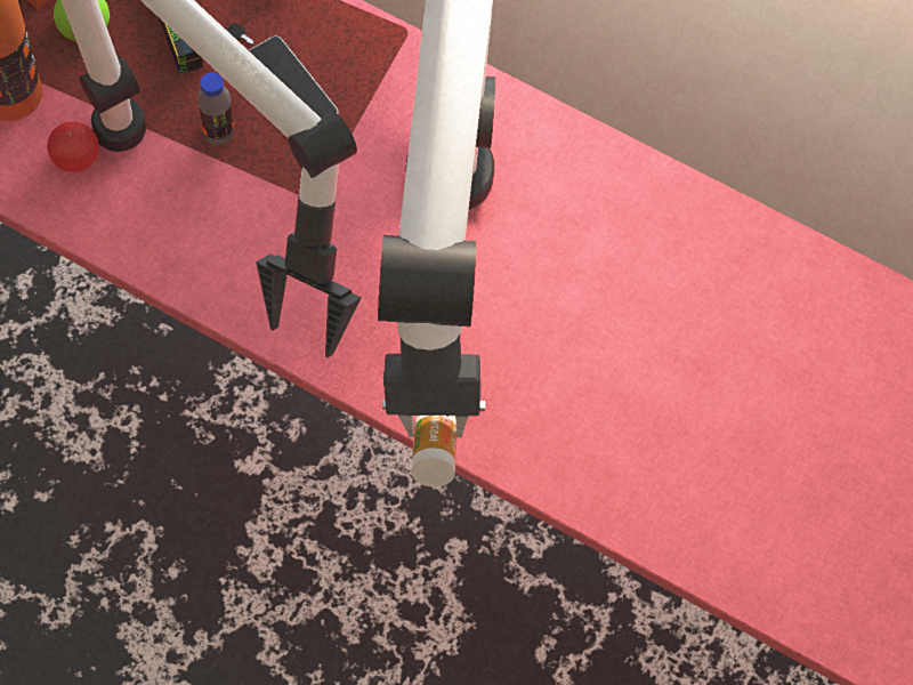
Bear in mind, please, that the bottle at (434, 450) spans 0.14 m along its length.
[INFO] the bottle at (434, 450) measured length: 0.14 m
